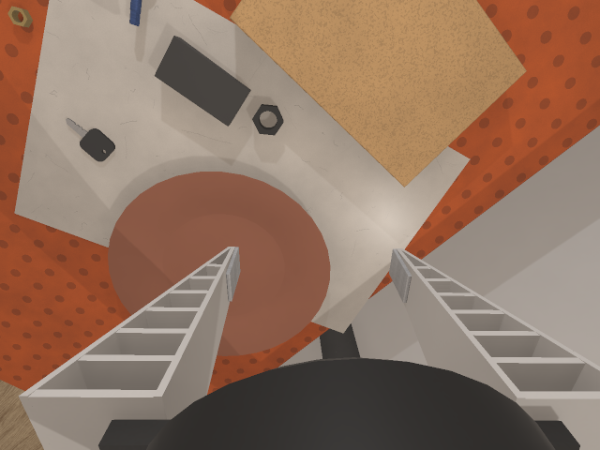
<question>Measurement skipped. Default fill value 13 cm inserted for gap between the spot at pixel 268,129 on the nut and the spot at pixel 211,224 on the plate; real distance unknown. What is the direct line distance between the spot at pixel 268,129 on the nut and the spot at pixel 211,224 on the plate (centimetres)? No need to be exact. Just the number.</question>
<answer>12</answer>
